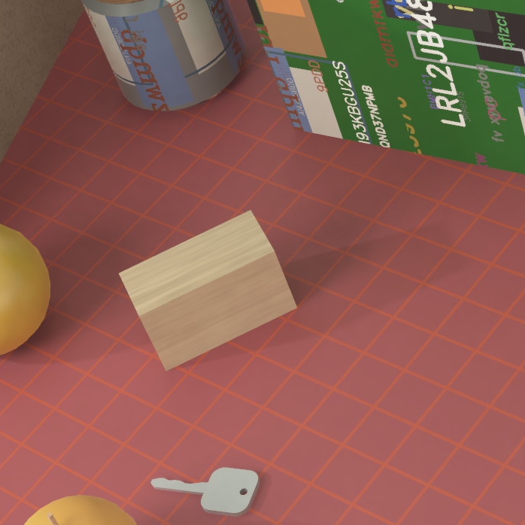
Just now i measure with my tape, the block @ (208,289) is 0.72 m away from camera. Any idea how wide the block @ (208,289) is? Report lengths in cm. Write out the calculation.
Distance from the camera = 72.0 cm, as given
Edge pixels: (142, 322), (276, 257)
Apparent size = sqrt((276 - 142)^2 + (322 - 257)^2) = 149 px
Focal length ≈ 1820 px
True size = distance from the camera * apparent size / focal length = 72.0 * 149 / 1820 = 5.9 cm
